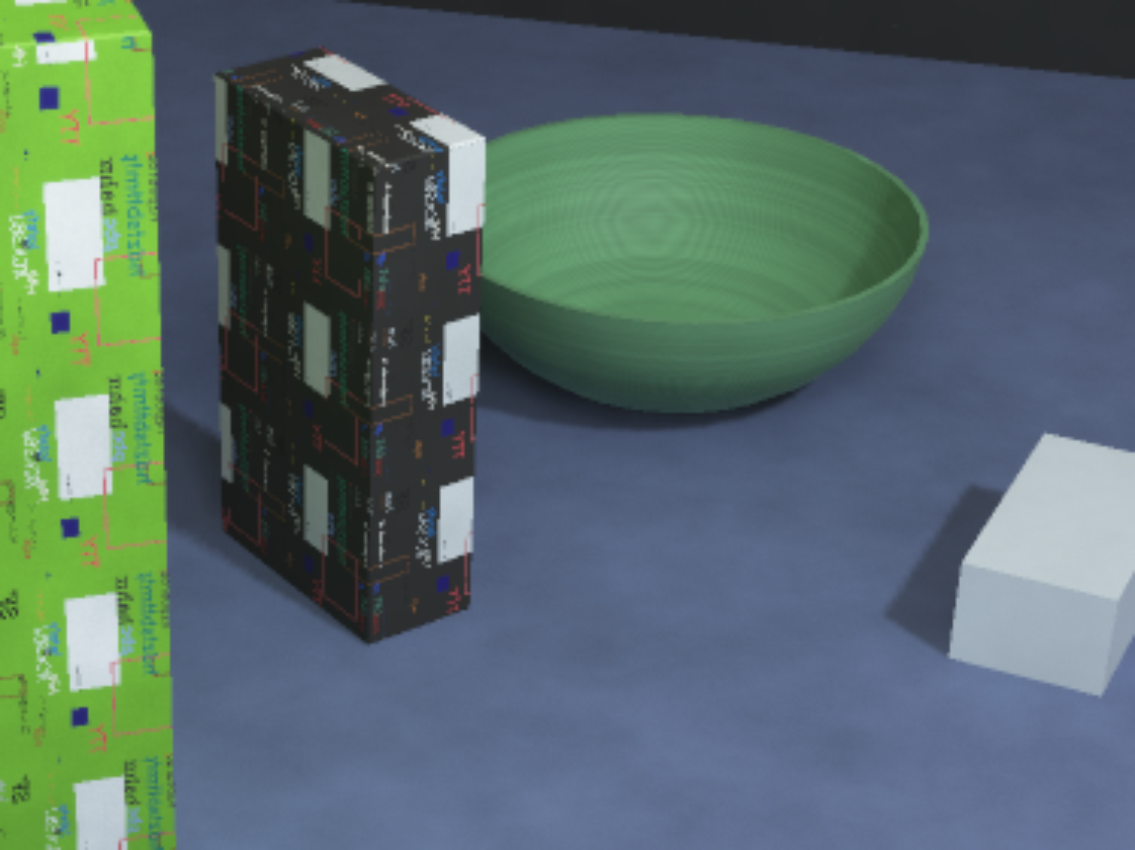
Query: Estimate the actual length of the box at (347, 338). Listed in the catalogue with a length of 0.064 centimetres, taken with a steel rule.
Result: It looks closer to 18.4 centimetres, so I'd double-check that 0.064 centimetres.
